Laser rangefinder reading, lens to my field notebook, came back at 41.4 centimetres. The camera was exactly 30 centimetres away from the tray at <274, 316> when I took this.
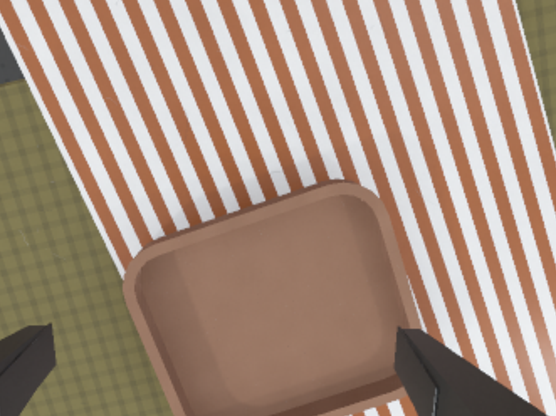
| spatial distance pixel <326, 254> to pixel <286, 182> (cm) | 5.5 |
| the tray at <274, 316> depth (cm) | 30 |
